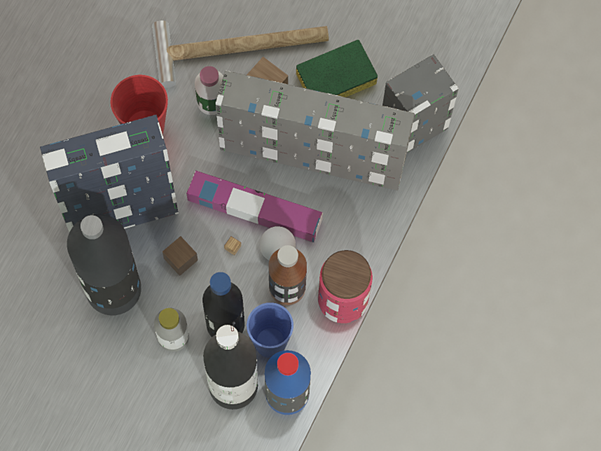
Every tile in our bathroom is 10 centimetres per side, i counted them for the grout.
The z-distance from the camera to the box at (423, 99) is 244 centimetres.
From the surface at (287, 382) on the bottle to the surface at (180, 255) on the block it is 31 centimetres.
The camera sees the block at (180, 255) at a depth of 249 centimetres.
